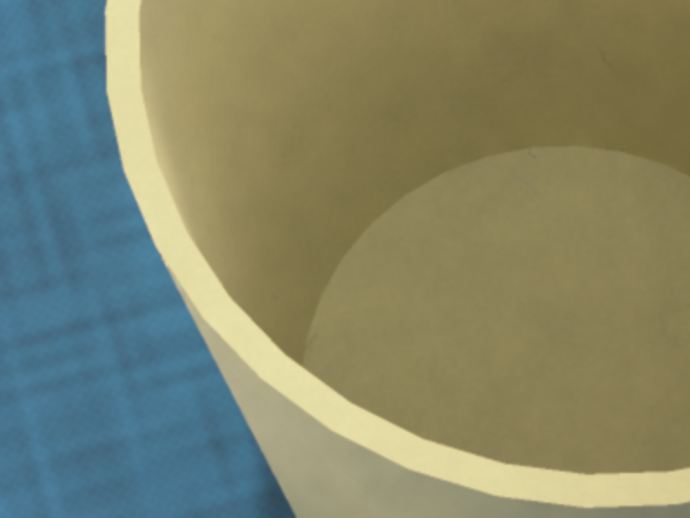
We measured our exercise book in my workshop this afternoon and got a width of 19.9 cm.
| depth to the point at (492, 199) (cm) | 57.6 |
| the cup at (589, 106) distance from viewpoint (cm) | 57 |
